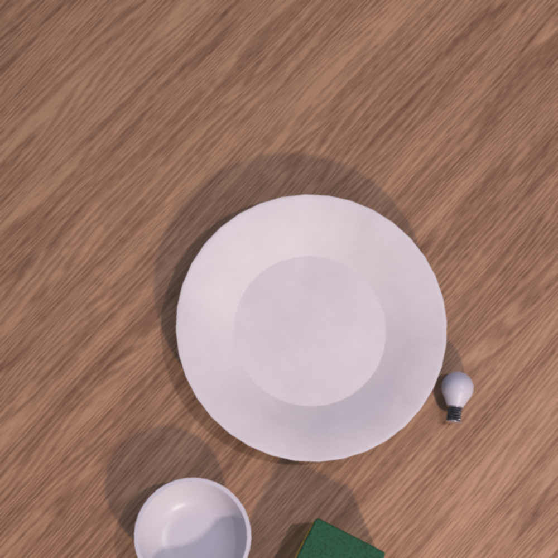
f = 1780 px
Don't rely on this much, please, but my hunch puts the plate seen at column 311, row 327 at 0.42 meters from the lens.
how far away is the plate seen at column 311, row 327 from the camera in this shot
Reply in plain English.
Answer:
The z-distance from the camera to the plate seen at column 311, row 327 is 1.34 meters.
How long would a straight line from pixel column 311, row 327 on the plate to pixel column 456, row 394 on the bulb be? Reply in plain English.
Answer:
Pixel column 311, row 327 on the plate and pixel column 456, row 394 on the bulb are 0.12 meters apart.
